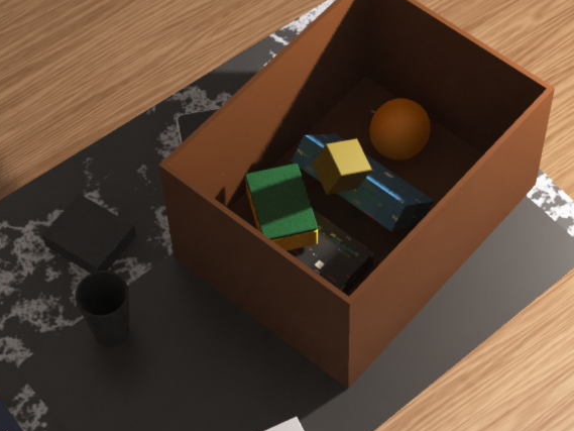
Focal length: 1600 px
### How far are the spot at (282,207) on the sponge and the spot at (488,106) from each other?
around 0.31 m

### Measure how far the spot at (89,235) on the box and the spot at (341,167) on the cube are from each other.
around 0.35 m

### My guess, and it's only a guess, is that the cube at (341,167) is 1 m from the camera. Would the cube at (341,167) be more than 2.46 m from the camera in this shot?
no

